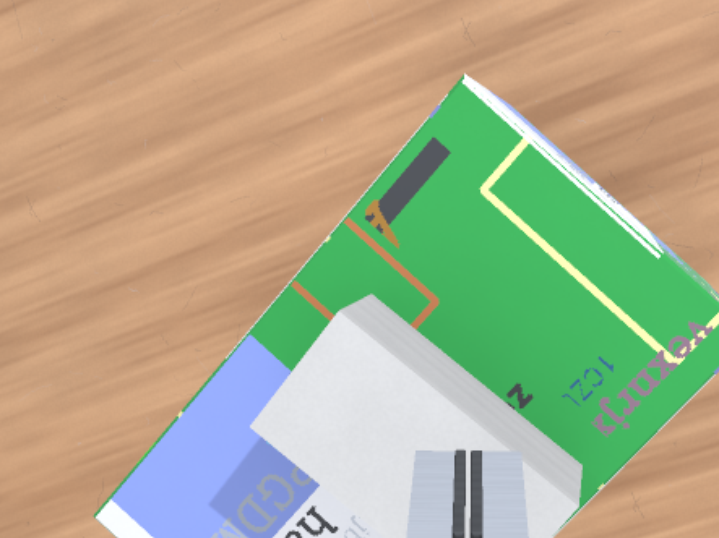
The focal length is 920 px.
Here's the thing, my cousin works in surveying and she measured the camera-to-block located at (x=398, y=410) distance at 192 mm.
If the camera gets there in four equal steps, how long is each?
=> That would be 48 mm.
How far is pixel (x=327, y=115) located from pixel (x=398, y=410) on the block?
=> I get 158 mm.
